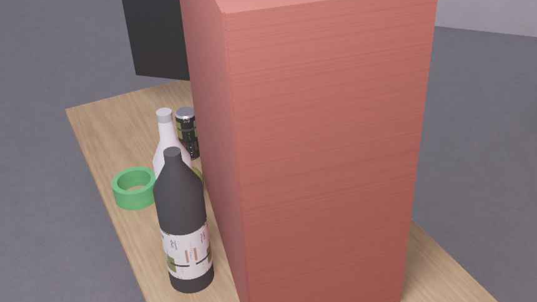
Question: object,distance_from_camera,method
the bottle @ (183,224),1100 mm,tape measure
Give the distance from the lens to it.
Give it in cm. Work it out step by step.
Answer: Depth ≈ 110.0 cm (as stated)
Answer: 110.0 cm
